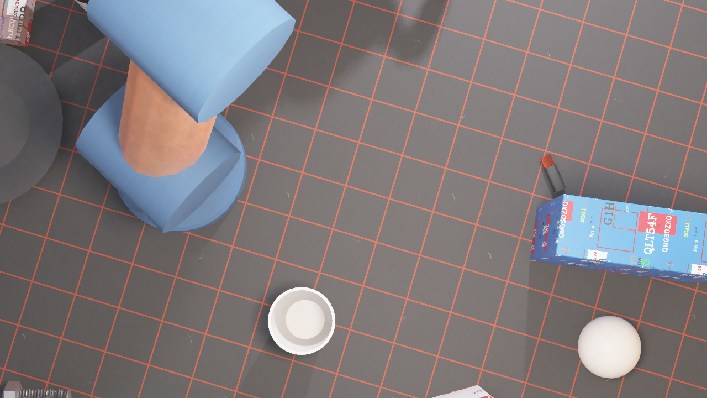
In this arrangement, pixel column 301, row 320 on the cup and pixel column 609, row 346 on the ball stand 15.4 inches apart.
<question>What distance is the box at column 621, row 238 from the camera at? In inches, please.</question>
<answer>That's 58.1 inches.</answer>
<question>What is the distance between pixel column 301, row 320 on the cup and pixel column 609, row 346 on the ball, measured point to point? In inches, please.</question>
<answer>From what you told me, 15.4 inches.</answer>
